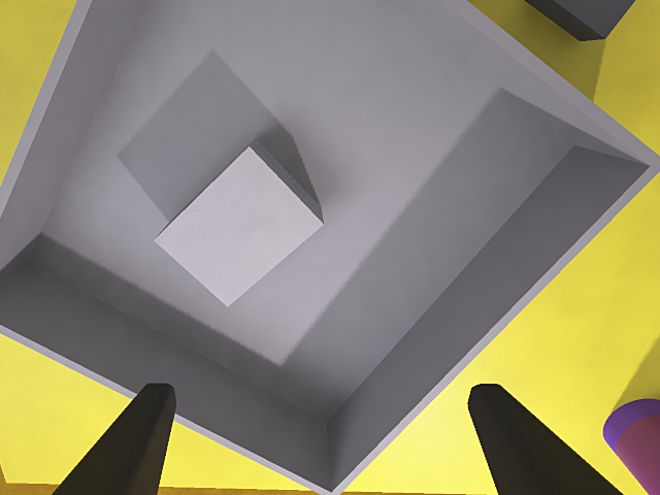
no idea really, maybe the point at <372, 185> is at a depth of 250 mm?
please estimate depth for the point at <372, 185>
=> 259 mm
